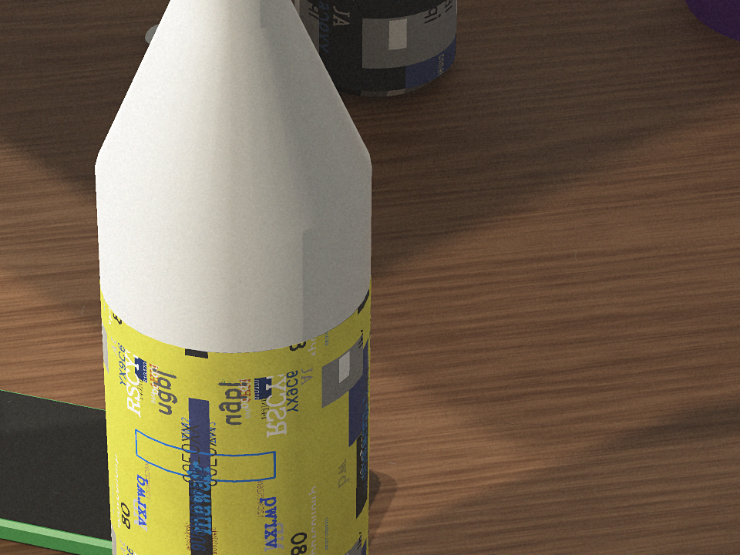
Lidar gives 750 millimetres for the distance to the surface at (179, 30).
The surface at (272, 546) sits 805 millimetres from the camera.
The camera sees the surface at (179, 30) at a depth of 750 millimetres.
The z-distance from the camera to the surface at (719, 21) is 1166 millimetres.
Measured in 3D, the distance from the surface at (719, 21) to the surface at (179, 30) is 451 millimetres.
